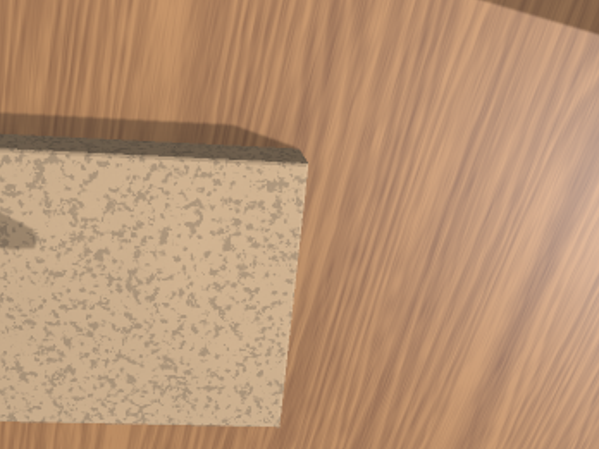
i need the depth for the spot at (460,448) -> 0.251 meters
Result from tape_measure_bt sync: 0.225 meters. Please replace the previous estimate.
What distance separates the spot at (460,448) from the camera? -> 0.225 meters
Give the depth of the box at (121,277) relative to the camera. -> 0.168 meters
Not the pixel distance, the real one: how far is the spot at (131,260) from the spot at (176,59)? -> 0.053 meters
